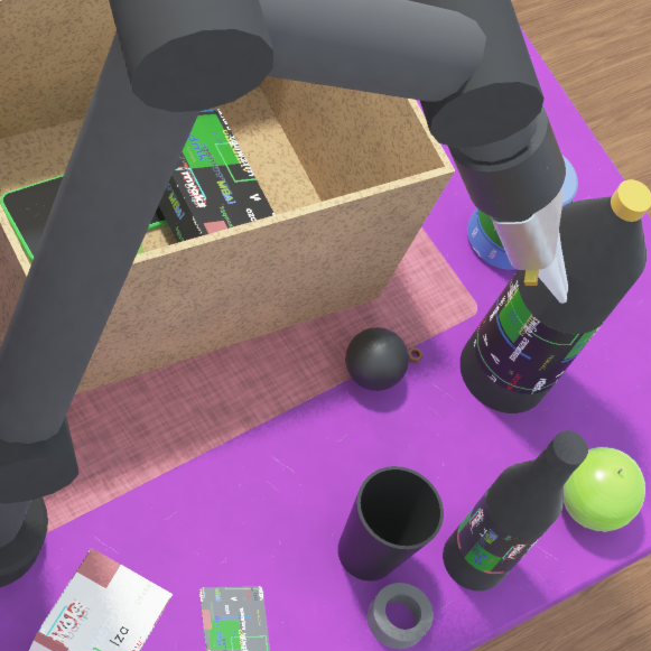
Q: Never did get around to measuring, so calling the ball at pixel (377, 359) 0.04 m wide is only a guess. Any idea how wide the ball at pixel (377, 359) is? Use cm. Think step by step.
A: Distance ≈ 190.5 cm
Opposite edges: (345, 359), (408, 359)
Size in pixels = 408 - 345 = 63 px
Focal length ≈ 2150 px
True size = distance · size in pixels / focal length = 190.5 · 63 / 2150 = 5.6 cm
